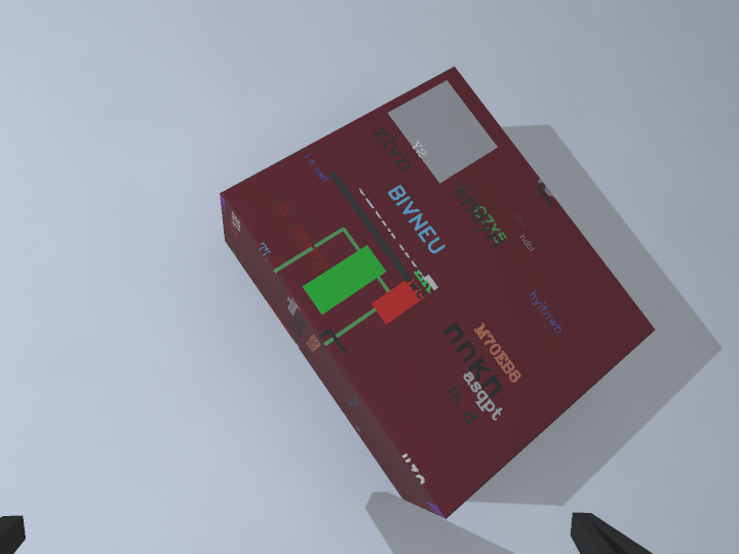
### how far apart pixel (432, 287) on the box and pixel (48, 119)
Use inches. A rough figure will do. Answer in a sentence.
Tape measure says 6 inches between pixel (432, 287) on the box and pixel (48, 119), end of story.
I get 6 inches.

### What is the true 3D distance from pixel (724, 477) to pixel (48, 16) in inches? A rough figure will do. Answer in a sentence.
It comes to 13 inches.

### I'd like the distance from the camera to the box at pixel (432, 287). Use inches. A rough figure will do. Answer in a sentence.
The camera is 6 inches from the box at pixel (432, 287).

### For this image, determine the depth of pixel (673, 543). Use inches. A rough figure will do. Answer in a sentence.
It's 8 inches away.

